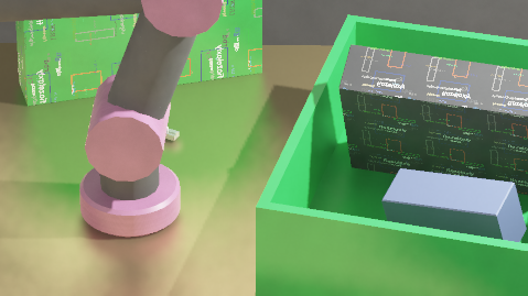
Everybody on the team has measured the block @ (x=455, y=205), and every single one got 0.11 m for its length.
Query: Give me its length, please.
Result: 0.11 m
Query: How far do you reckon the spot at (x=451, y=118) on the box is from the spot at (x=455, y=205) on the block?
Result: around 0.13 m
